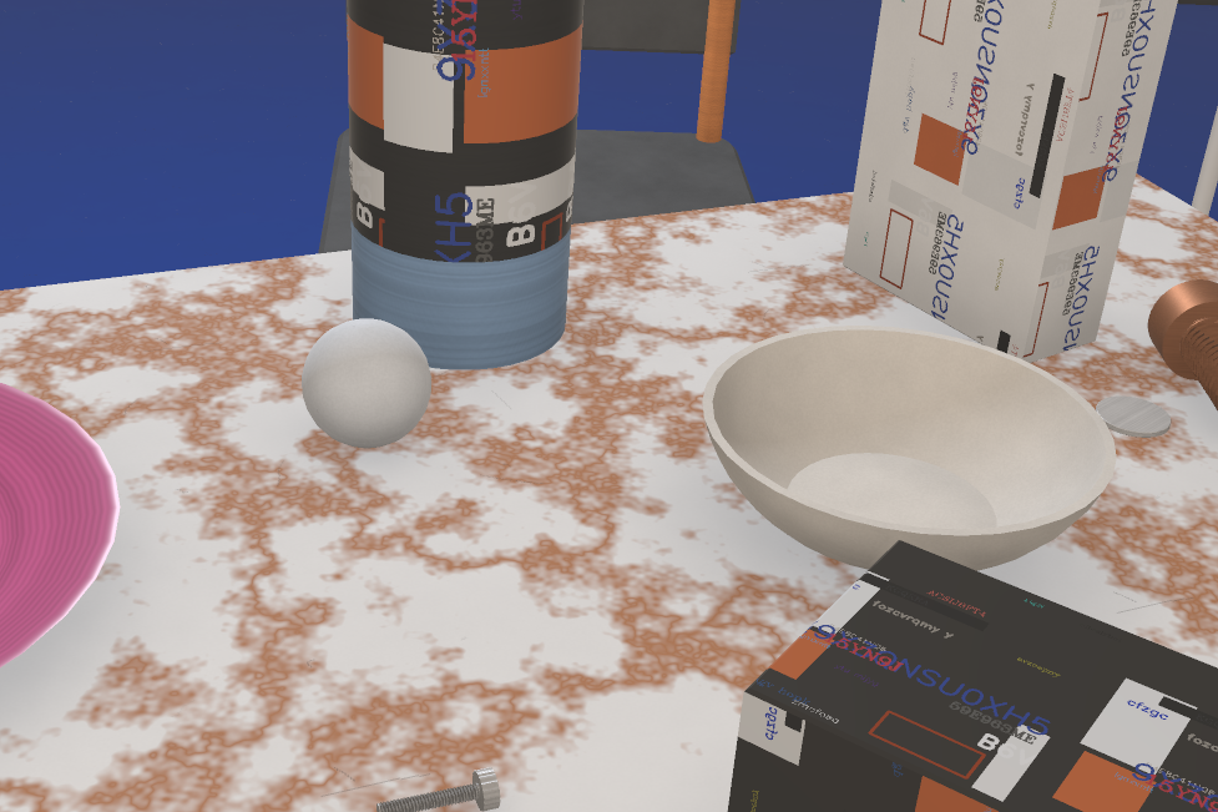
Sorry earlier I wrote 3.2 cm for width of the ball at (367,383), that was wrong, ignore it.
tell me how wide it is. about 3.8 cm
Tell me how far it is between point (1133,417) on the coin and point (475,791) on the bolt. about 29 cm
